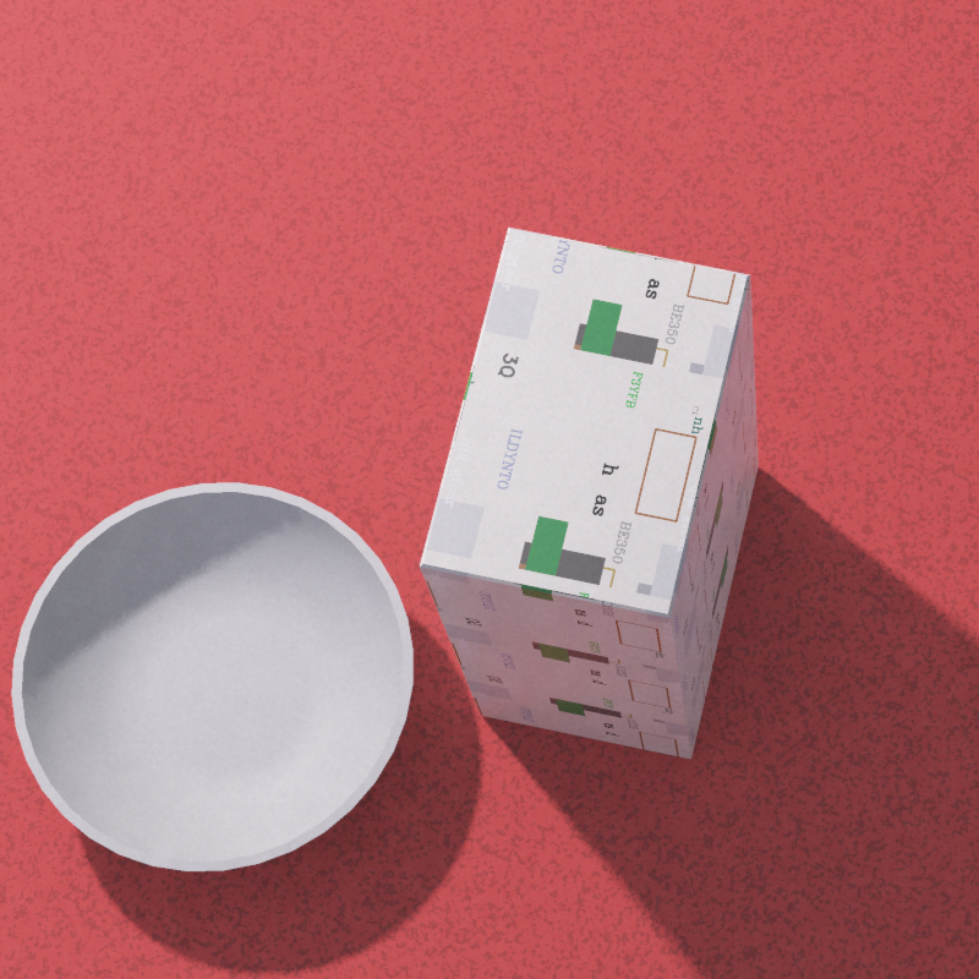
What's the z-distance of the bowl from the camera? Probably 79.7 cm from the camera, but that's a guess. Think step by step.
Physical size: about 12.0 cm
Opposite edges: (69, 820), (355, 534)
Size in pixels = sqrt((355 - 69)^2 + (820 - 534)^2) = 404 px
Focal length: about 3060 px
Depth = focal length * physical size / size in pixels = 3060 * 12.0 / 404 = 90.9 cm
